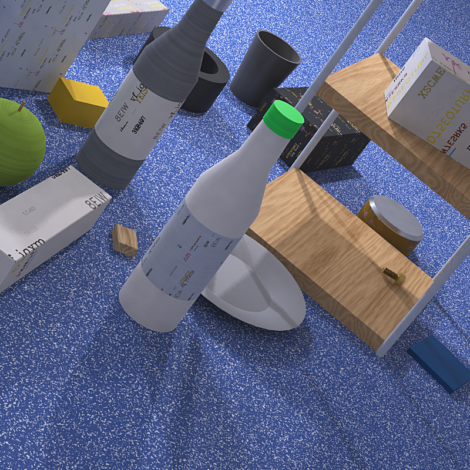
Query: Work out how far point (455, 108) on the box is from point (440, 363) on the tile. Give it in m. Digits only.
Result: 0.29
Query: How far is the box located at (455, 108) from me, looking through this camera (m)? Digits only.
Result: 1.24
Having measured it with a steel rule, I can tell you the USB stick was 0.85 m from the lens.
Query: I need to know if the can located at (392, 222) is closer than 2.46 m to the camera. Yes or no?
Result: Yes
